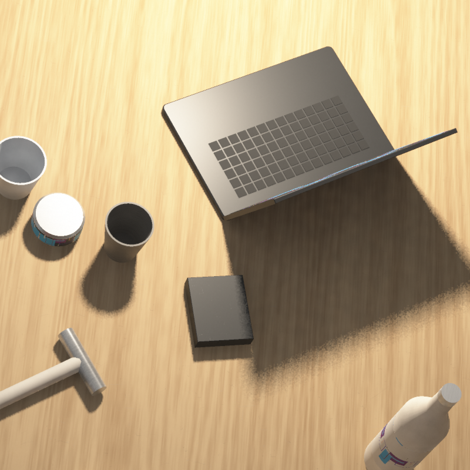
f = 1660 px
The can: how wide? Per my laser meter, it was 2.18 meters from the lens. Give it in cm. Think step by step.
Distance = 218.0 cm (given)
Endpoints: (33, 212), (83, 226)
Apparent span = sqrt((83 - 33)^2 + (226 - 212)^2) = 52 px
True span = distance * apparent span / focal length = 218.0 * 52 / 1660 = 6.8 cm
